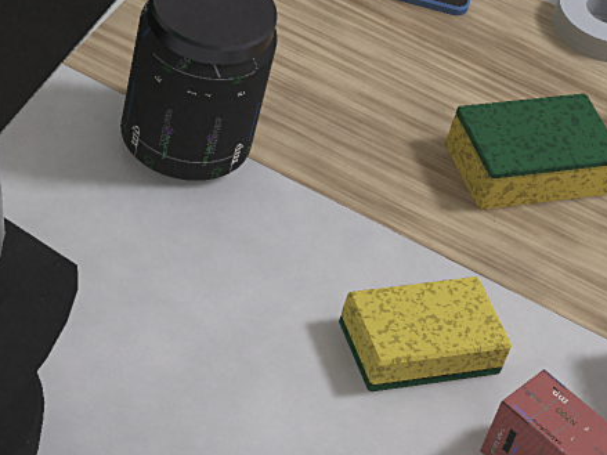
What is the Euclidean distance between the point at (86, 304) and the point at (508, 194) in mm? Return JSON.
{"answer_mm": 290}
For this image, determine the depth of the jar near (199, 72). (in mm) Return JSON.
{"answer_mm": 1179}
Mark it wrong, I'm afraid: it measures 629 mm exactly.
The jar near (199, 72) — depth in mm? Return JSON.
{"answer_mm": 629}
